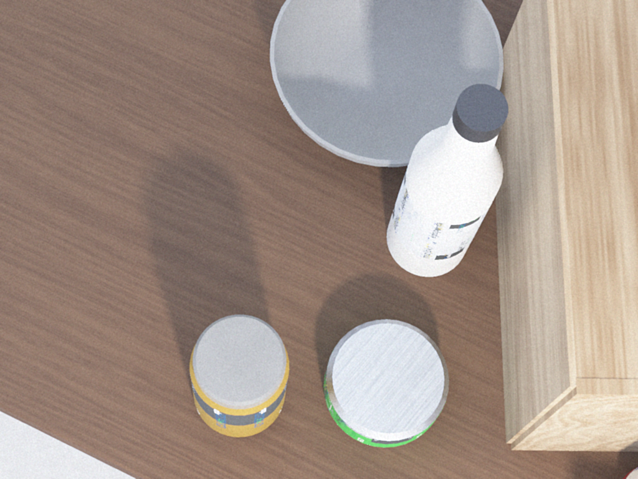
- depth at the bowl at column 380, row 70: 1 metre
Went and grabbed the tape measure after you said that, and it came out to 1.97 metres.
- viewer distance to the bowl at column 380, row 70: 1.97 metres
